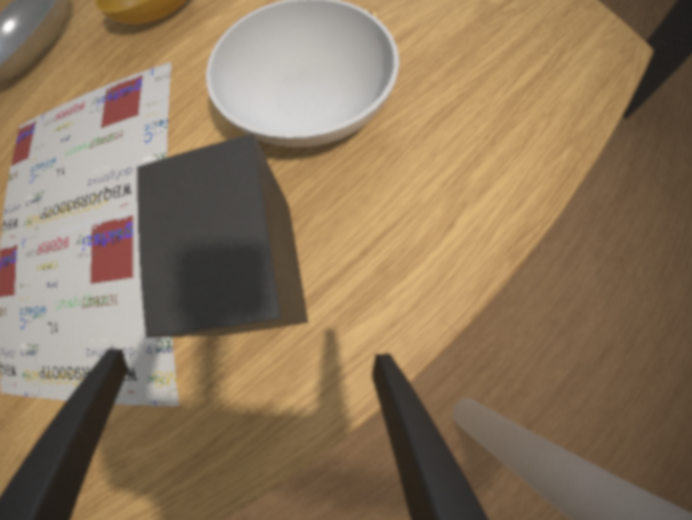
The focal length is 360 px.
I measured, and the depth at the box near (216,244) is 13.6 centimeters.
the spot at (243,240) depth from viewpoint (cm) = 13.6
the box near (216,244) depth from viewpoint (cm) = 13.6
